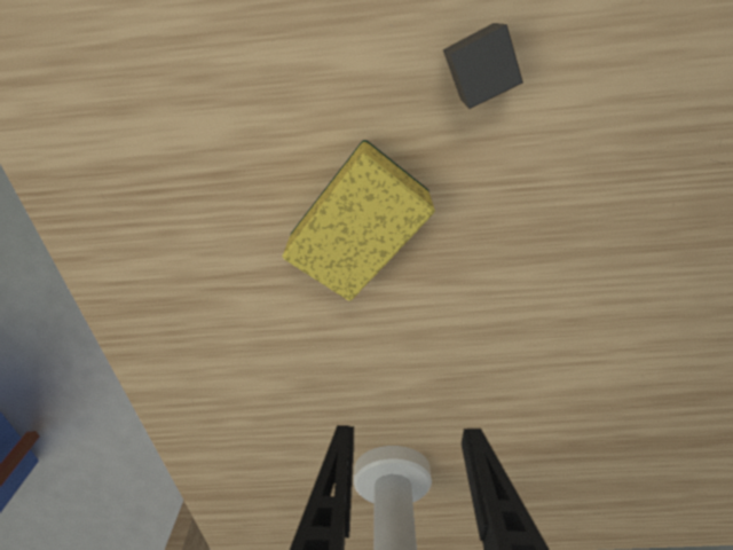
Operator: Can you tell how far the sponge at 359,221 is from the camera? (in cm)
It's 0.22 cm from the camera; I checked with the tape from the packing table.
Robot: I think there's been a mix-up: it looks like 30.1 cm, not 0.22 cm.
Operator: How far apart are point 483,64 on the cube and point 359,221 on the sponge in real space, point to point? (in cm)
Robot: about 12.3 cm
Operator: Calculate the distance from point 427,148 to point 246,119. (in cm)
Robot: about 13 cm
